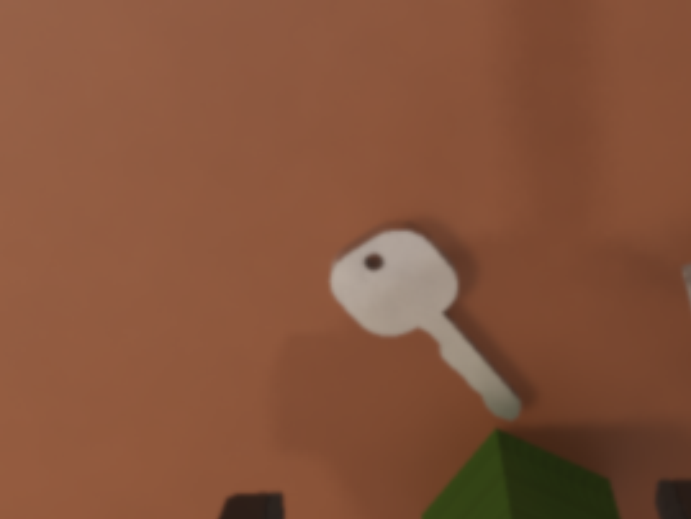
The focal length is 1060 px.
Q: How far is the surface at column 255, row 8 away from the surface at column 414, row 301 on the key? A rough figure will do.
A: Approx. 6 cm.
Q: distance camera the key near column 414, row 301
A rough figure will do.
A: Approx. 21 cm.
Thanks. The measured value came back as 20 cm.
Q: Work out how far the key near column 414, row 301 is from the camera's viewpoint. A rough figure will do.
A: 20 cm.
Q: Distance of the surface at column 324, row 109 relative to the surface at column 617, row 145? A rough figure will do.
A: Approx. 5 cm.
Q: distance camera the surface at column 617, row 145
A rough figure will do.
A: Approx. 19 cm.
